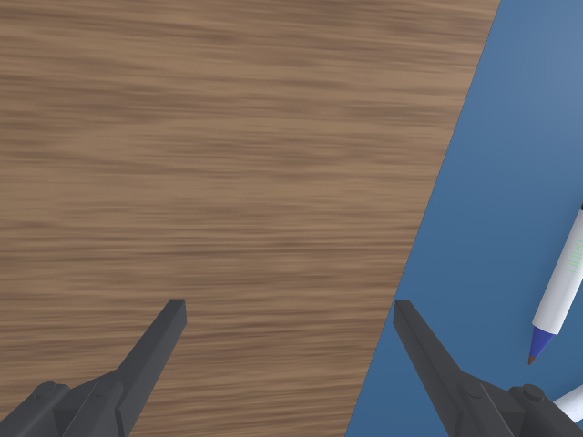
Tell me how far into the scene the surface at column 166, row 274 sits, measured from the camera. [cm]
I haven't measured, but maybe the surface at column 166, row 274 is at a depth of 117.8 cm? 14.8
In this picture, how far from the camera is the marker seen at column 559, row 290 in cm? 16.7
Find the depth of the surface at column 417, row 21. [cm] 13.8
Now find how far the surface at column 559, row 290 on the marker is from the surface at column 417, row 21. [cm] 14.5
